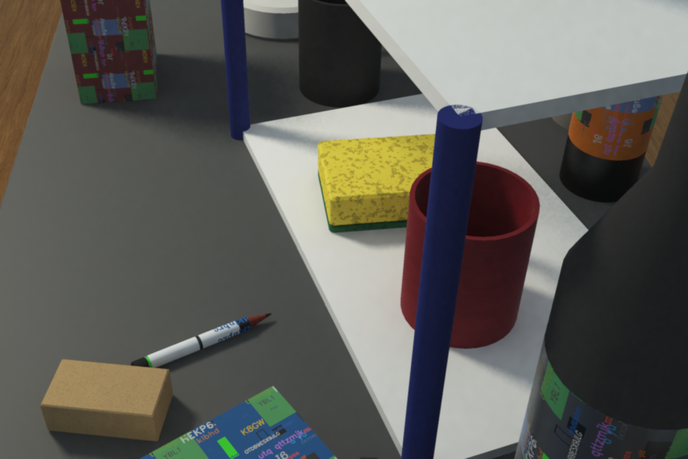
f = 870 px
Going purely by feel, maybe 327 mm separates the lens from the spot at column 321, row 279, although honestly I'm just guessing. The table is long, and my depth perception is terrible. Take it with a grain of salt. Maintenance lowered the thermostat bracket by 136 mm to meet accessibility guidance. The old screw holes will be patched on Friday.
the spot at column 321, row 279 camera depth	589 mm
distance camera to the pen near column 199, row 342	544 mm
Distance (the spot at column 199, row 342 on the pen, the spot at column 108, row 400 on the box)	74 mm
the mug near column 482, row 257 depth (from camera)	495 mm
